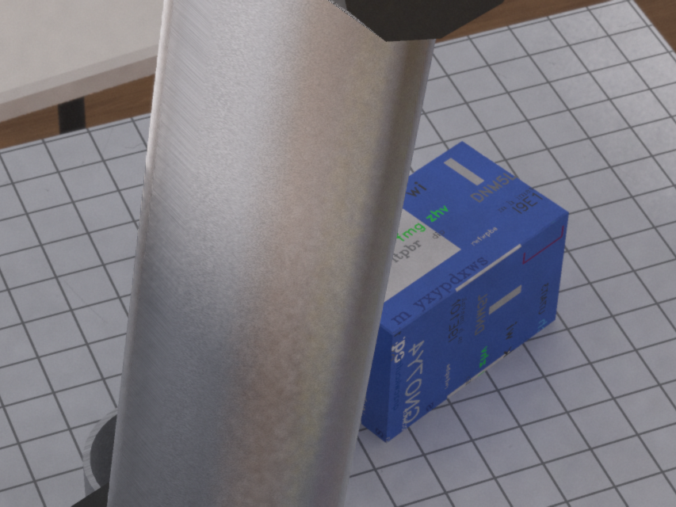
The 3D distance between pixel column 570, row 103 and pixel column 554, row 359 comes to 0.198 m.
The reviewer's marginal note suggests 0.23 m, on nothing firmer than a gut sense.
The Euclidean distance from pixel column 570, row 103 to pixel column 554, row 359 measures 0.198 m.
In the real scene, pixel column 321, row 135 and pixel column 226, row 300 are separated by 0.071 m, point to point.
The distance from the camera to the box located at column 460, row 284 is 1.121 m.
